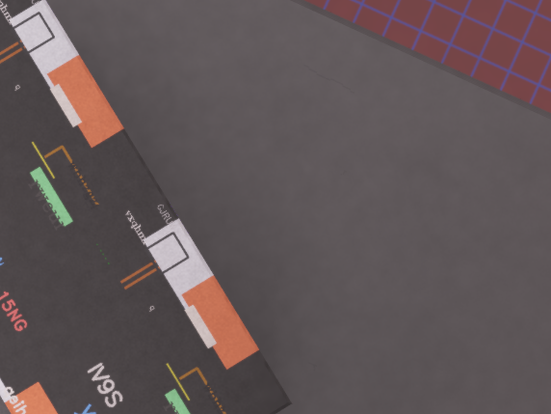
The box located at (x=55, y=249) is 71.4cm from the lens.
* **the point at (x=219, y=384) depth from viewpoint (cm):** 71.4
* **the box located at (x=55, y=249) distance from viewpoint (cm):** 71.4
